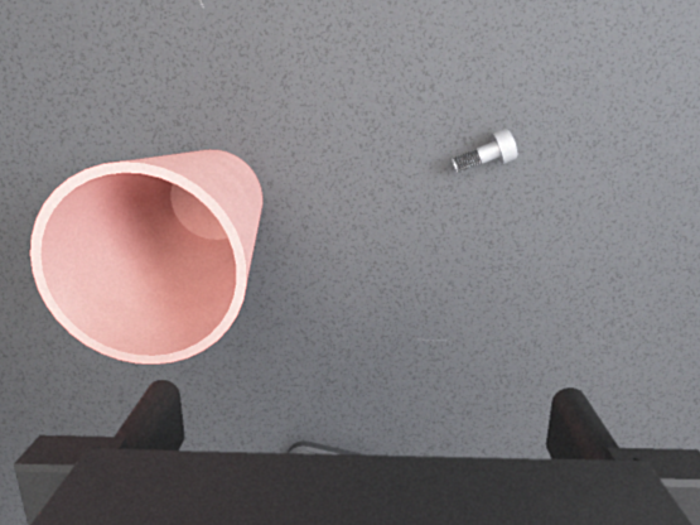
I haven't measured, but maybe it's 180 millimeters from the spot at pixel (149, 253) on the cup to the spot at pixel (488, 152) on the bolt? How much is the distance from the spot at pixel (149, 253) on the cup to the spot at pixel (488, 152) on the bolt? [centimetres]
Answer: Approximately 16 centimeters.
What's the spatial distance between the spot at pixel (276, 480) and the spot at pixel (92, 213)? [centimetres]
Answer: Approximately 14.4 centimeters.
